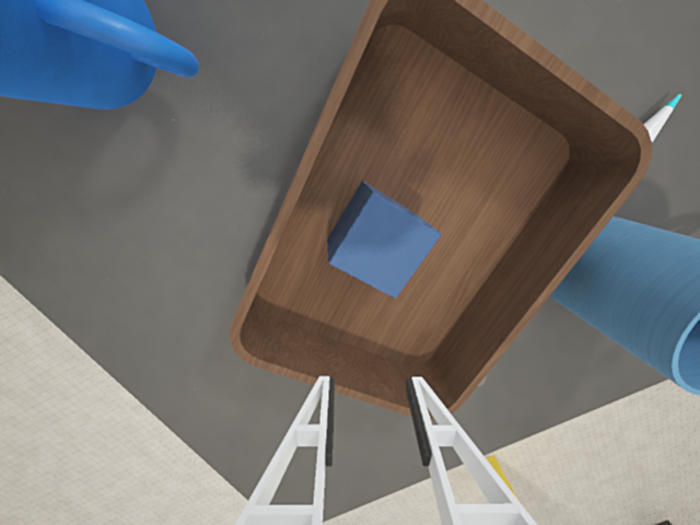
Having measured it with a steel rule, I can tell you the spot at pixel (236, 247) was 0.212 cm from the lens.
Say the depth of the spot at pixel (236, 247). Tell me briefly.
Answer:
It looks closer to 0.212 meters, so I'd double-check that 0.212 cm.
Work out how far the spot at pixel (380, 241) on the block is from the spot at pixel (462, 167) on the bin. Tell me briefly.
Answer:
0.084 meters or so.
